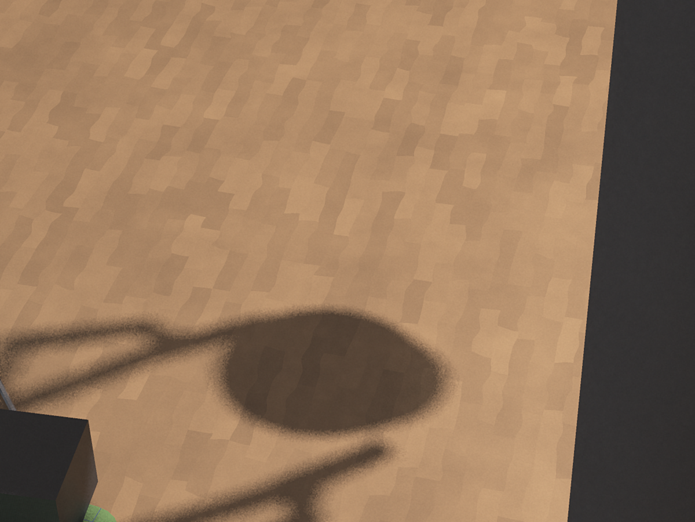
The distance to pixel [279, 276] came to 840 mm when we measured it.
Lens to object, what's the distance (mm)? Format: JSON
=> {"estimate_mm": 840}
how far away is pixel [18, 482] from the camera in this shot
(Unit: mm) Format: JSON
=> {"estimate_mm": 673}
